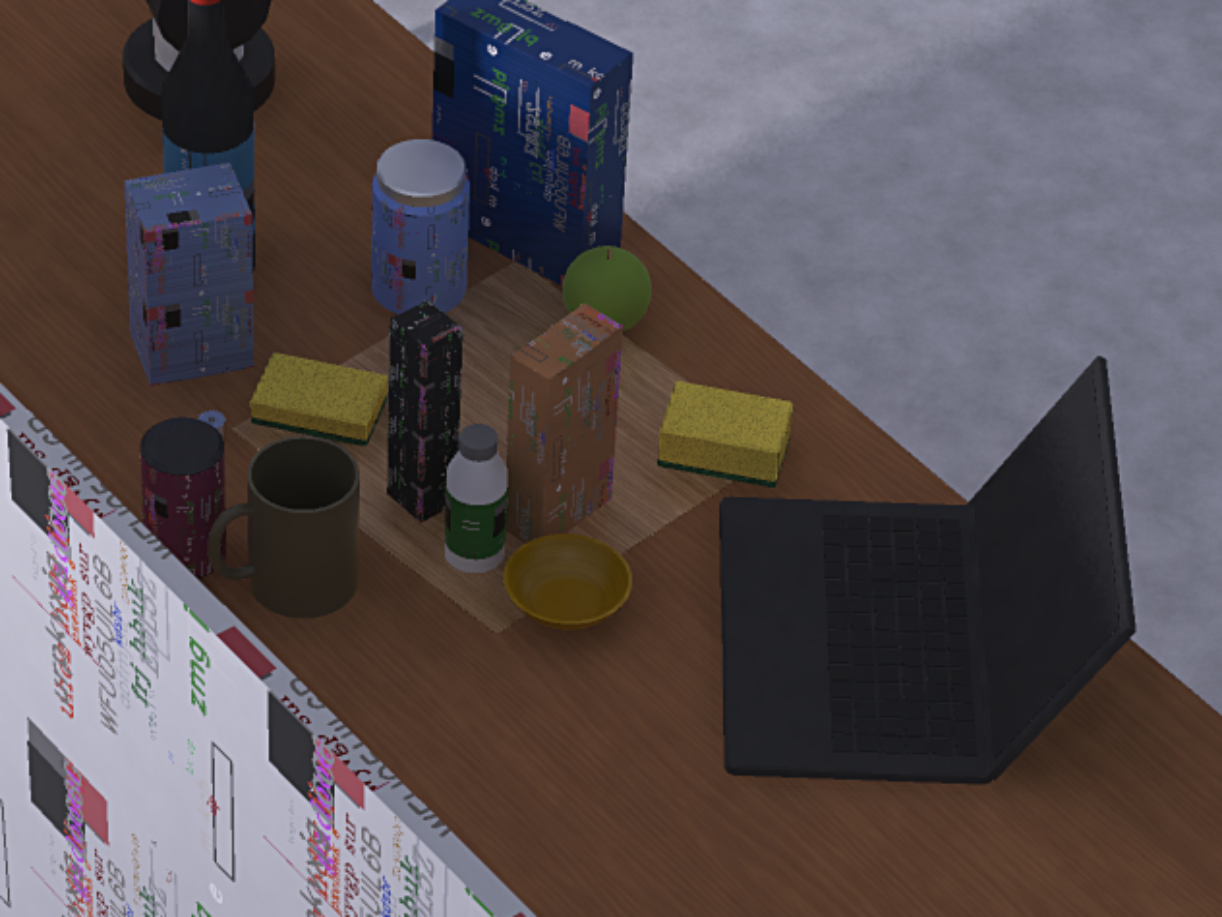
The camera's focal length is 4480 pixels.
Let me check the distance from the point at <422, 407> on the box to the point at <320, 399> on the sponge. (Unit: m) 0.18
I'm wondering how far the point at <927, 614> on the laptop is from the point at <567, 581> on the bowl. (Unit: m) 0.29
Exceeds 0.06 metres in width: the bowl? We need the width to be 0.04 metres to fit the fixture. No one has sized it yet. yes
